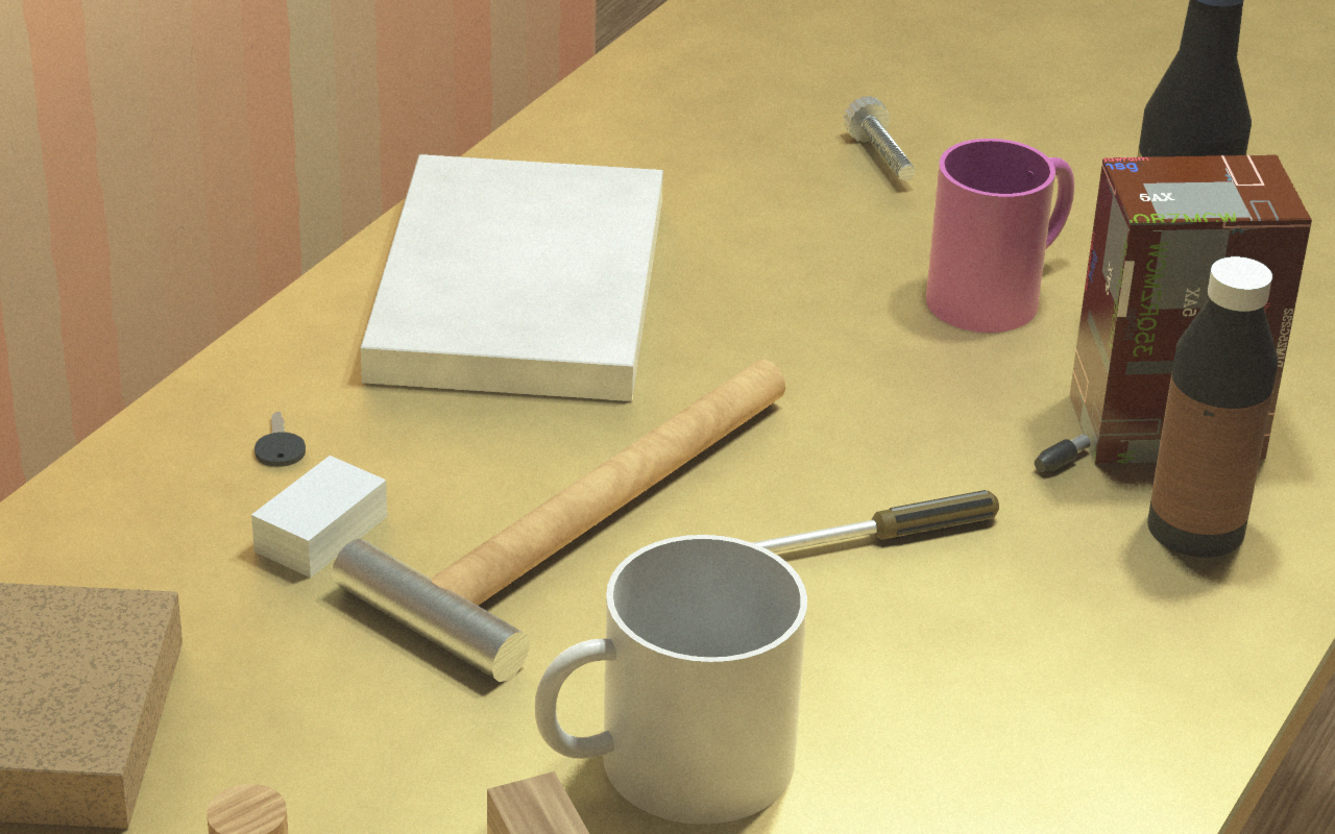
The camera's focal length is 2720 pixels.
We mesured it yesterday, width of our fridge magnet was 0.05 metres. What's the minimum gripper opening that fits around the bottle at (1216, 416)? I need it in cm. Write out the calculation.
Depth ≈ 138.3 cm
Opposite edges: (1167, 397), (1267, 416)
Size in pixels = √((1267 - 1167)² + (416 - 397)²) = 102 px
Real size = depth × size in pixels / focal length = 138.3 × 102 / 2720 = 5.2 cm
